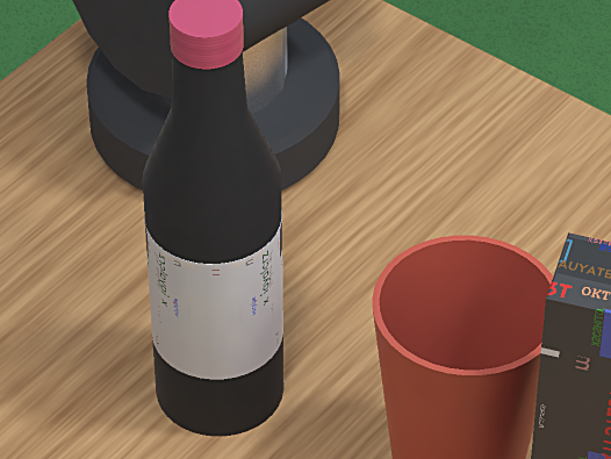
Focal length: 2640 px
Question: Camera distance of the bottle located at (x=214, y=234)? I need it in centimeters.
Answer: Roughly 111.7 centimetres from the viewpoint.

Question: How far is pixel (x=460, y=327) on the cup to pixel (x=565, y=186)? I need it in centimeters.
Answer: Just about 17.8 centimetres.

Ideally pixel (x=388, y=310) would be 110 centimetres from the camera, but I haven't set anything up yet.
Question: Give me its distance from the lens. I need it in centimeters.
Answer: 113.7 centimetres or so.

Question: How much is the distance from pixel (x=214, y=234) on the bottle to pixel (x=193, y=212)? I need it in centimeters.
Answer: ~1.4 centimetres

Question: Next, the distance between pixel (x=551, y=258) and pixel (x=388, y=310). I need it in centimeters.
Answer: That's roughly 17.7 centimetres.

